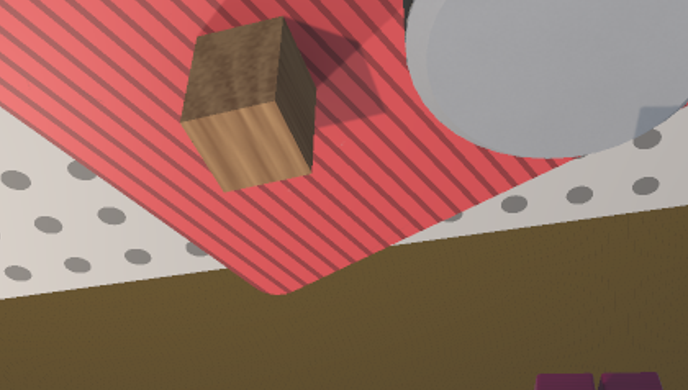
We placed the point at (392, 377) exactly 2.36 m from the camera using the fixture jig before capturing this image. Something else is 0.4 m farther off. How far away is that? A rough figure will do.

2.76 m

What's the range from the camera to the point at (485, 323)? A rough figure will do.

2.18 m

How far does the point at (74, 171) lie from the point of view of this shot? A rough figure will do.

0.52 m

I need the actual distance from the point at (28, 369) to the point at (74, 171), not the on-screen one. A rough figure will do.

1.97 m

